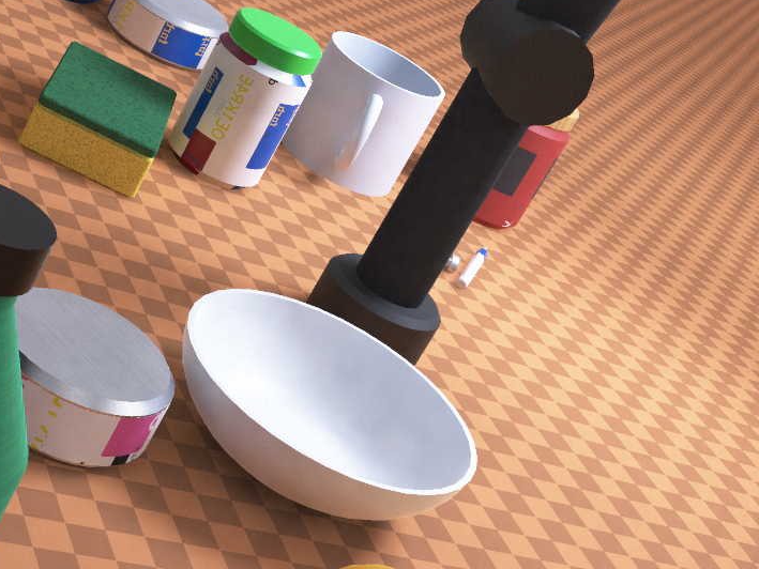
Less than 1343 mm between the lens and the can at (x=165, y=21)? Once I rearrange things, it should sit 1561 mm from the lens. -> Yes.
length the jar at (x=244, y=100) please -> 107 mm.
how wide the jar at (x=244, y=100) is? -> 61 mm.
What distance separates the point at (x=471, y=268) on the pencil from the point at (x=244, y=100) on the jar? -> 202 mm.
